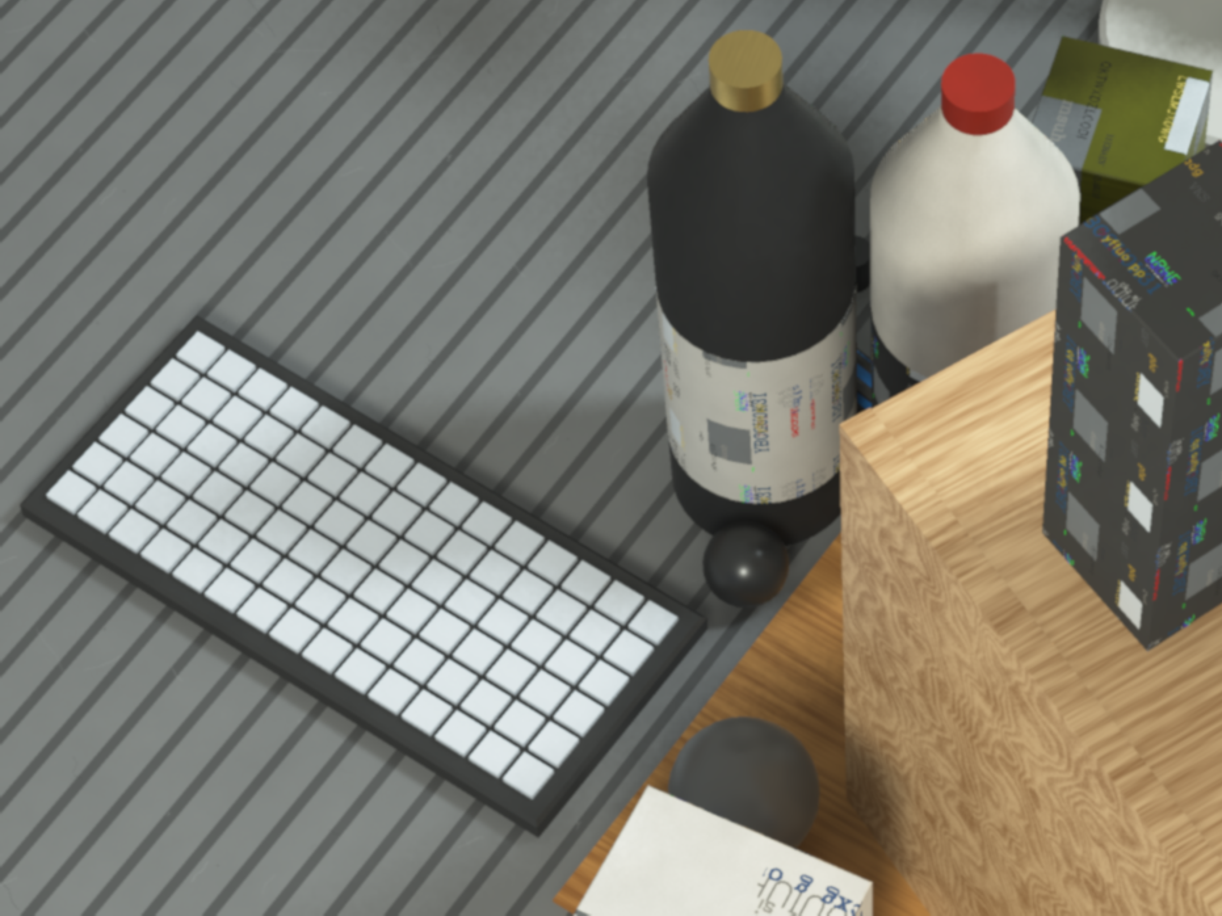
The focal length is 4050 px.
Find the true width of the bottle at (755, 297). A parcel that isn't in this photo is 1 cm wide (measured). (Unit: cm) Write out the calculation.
Depth ~ 174.6 cm
Edges: (656, 290), (854, 285)
Apparent size = sqrt((854 - 656)**2 + (290 - 285)**2) = 198 px
Physical size = depth * apparent size / focal length = 174.6 * 198 / 4050 = 8.5 cm
